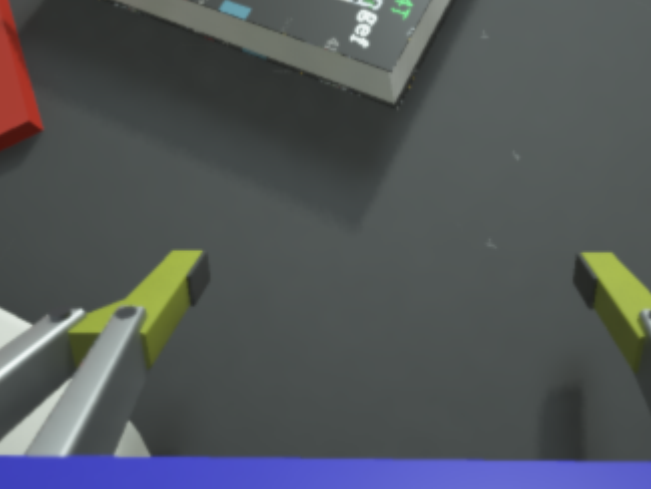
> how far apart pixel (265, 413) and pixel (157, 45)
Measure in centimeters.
15.3
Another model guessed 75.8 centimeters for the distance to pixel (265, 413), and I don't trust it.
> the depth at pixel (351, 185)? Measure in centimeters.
19.6
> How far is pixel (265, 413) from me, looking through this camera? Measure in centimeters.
18.1
